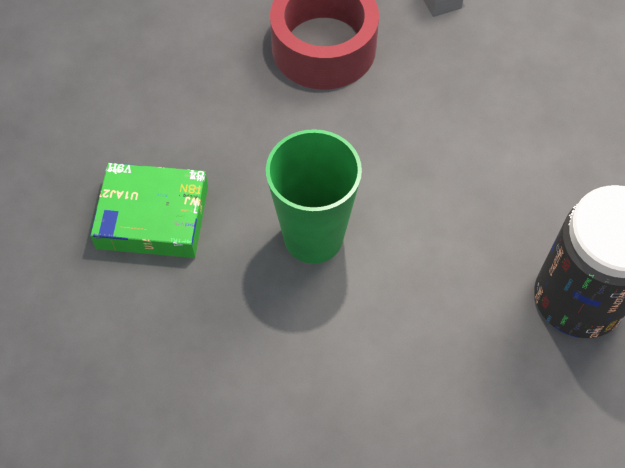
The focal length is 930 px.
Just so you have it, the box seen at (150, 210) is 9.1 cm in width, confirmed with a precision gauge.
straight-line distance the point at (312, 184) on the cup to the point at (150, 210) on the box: 14.3 cm.
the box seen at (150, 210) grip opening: 9.1 cm.
